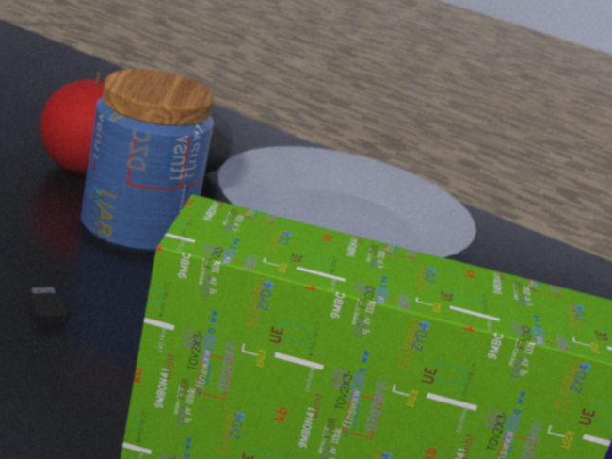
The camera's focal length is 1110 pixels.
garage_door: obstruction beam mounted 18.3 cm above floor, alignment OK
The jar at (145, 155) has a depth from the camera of 75.3 cm.
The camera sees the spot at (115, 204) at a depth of 77 cm.
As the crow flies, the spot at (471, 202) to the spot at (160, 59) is 113.6 cm.
